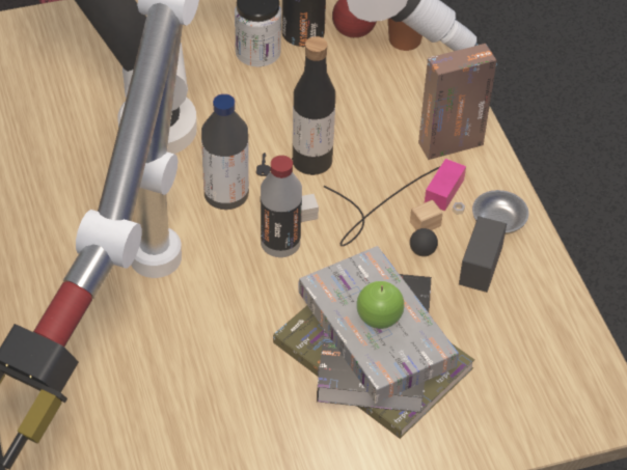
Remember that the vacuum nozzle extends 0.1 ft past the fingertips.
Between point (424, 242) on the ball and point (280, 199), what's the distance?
It comes to 0.7 ft.
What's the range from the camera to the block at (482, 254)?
Roughly 6.9 ft from the viewpoint.
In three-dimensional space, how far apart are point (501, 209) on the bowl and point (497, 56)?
4 ft
